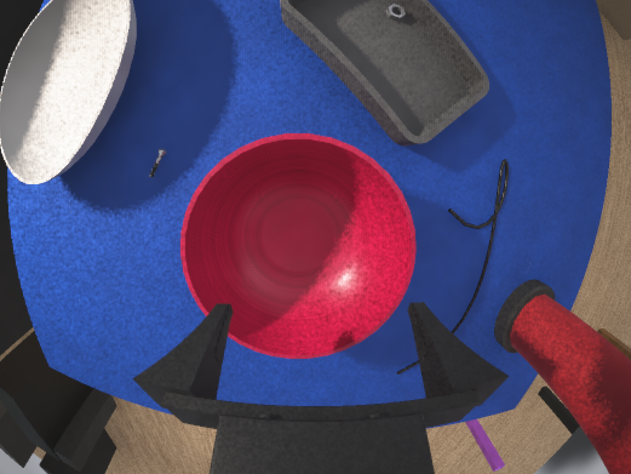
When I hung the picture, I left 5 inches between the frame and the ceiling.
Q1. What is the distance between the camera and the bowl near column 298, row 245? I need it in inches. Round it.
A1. 8 inches

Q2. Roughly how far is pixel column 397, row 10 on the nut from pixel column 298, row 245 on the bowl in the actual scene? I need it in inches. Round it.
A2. 8 inches

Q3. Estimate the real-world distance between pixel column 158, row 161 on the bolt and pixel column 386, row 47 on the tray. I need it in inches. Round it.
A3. 8 inches

